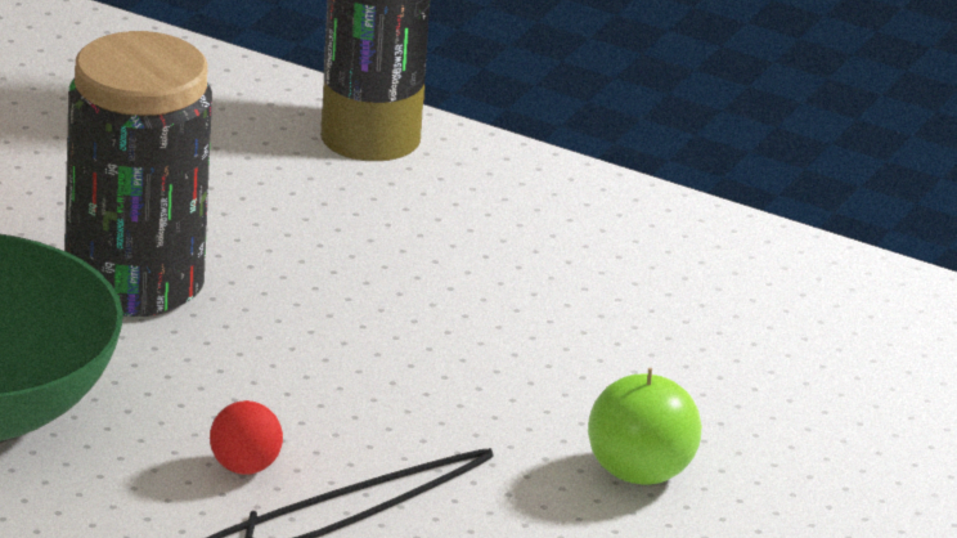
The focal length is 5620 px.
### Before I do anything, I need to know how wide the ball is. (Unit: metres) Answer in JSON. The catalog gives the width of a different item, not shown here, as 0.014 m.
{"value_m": 0.04}

